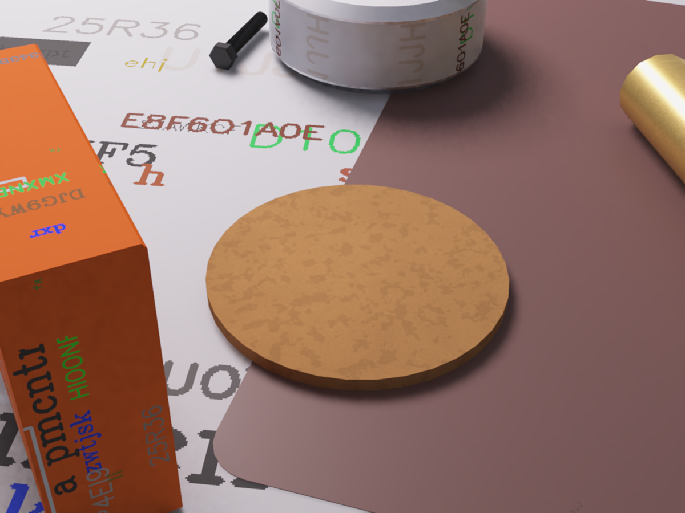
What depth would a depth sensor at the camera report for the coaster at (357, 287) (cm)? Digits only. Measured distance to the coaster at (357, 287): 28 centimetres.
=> 28
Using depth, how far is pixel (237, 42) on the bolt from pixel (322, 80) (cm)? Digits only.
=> 4.3
